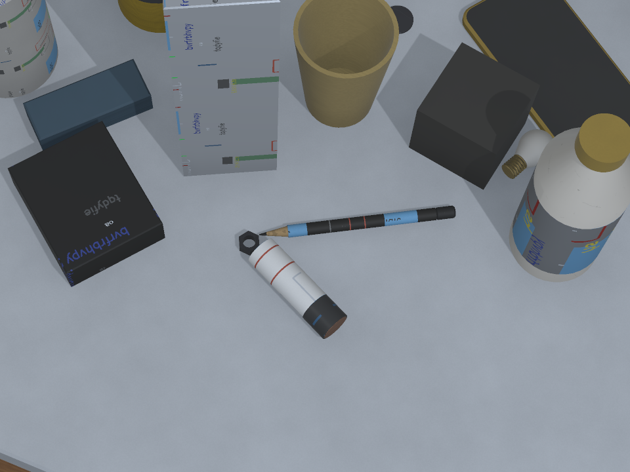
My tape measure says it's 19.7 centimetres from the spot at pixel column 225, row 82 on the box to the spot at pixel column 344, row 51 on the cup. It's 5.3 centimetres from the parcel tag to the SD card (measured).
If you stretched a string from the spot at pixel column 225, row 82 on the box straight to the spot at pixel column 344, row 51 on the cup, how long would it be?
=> 19.7 centimetres.
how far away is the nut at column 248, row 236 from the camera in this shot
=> 123.2 centimetres.
